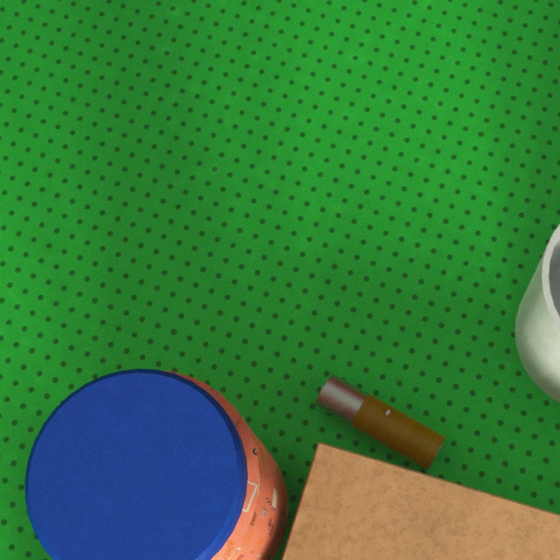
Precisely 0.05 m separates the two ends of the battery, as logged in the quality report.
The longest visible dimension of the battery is 0.05 m.
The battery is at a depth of 0.39 m.
